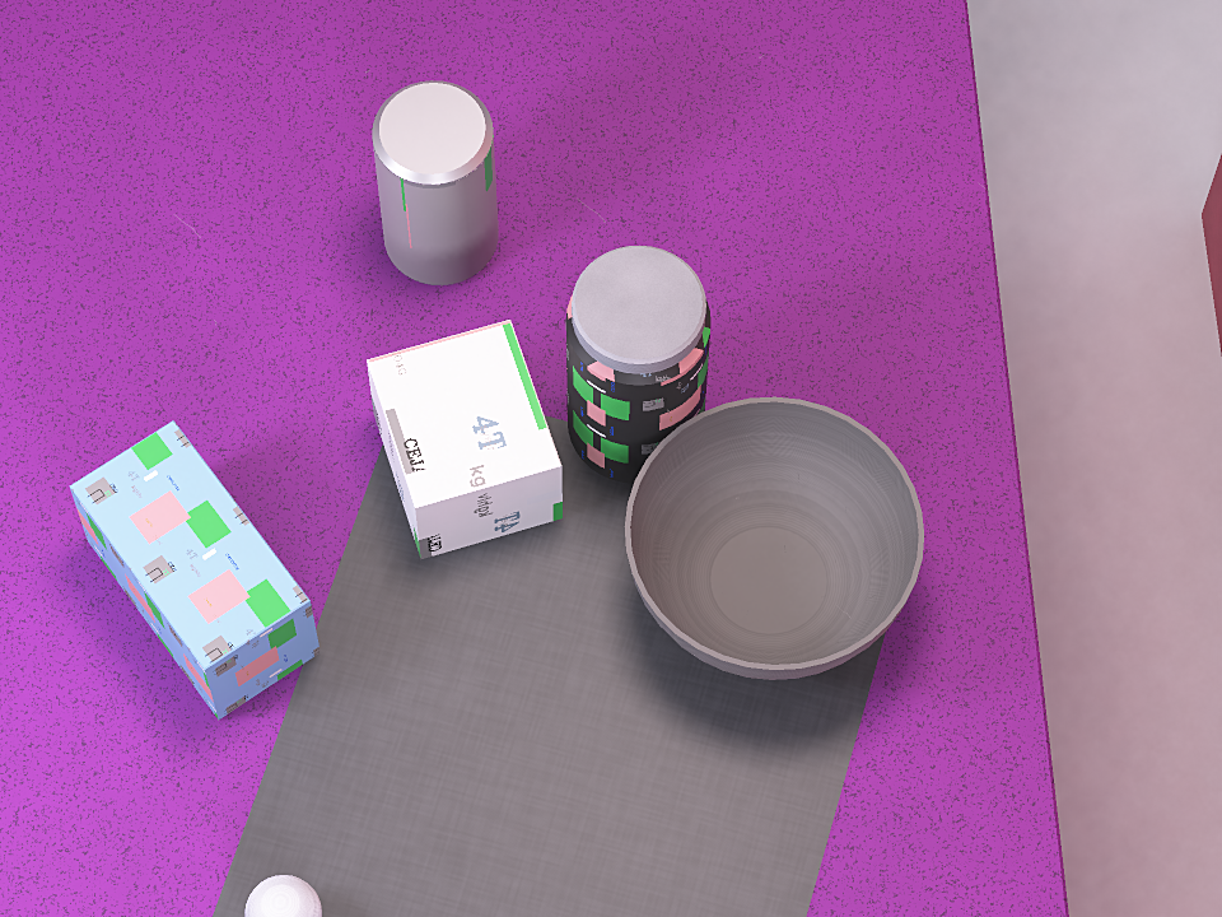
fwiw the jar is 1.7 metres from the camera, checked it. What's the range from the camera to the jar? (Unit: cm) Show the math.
Distance from the camera = 170.0 cm, as given
No estimate is needed, so the answer is 170.0 cm.
